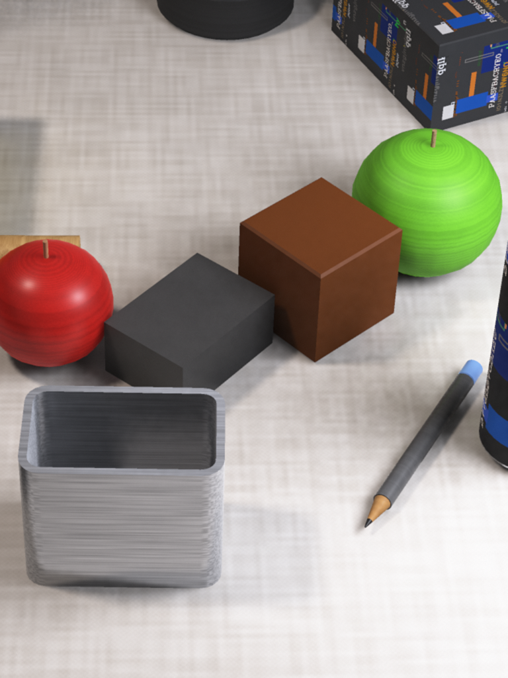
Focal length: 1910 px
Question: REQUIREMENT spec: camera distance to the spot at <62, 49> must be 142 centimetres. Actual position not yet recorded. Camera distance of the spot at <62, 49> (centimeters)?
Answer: 121 centimetres

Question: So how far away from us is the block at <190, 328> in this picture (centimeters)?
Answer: 96 centimetres

